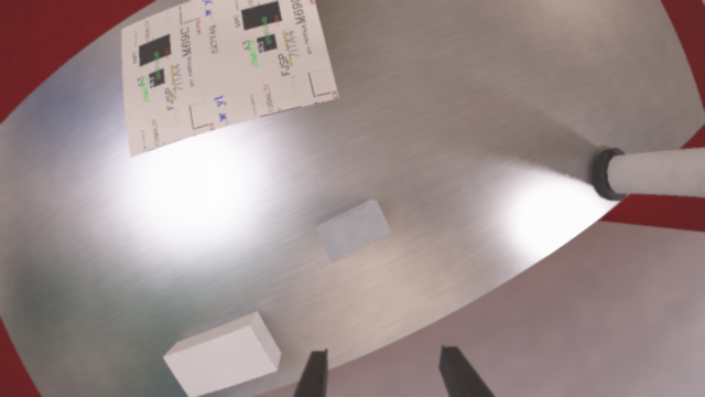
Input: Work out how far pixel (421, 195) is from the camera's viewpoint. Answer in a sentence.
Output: It's roughly 41.2 cm from the lens.
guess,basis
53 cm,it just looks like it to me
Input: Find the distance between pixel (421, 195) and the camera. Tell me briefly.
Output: 41.2 cm.
